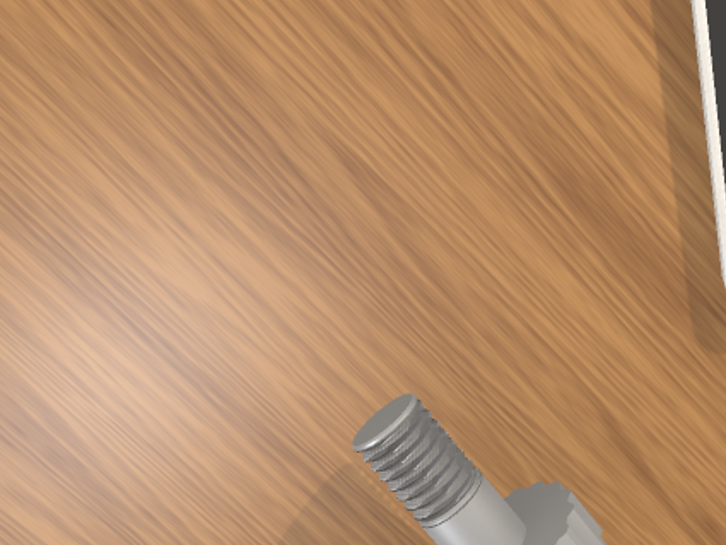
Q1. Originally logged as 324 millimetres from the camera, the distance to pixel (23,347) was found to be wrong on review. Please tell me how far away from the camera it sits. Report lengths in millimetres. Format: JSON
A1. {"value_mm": 247}

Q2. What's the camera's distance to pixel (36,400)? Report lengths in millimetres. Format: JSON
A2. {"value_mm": 252}

